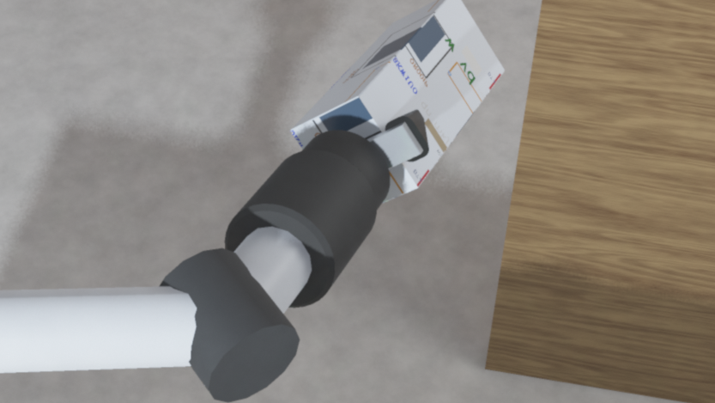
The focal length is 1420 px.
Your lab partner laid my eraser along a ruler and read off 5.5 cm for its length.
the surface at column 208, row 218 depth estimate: 252.8 cm
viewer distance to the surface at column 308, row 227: 80.8 cm
